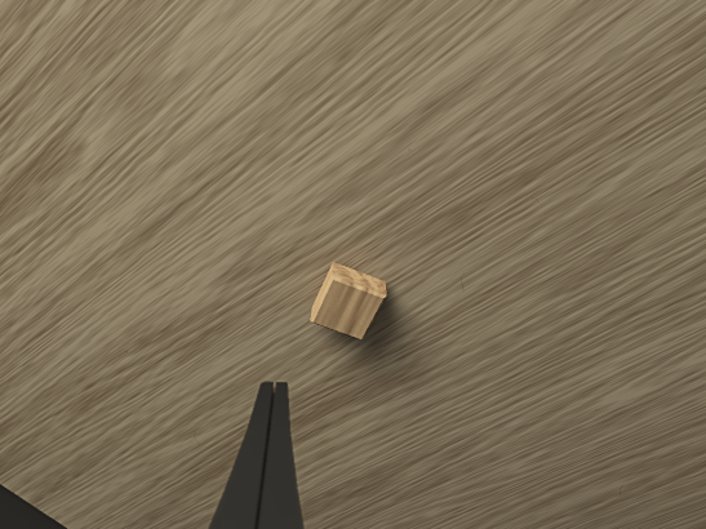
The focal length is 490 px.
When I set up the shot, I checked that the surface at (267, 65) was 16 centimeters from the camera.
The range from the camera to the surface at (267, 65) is 16 centimeters.
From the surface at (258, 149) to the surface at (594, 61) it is 11.4 centimeters.
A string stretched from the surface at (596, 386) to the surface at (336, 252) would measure 13.2 centimeters.
